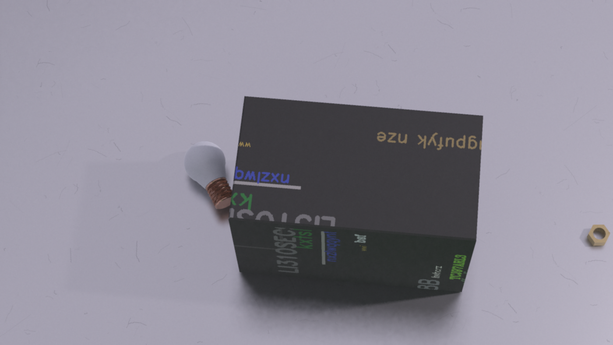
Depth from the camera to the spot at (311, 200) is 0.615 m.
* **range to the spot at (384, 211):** 0.612 m
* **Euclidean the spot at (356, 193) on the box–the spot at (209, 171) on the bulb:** 0.101 m
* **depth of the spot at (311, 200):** 0.615 m
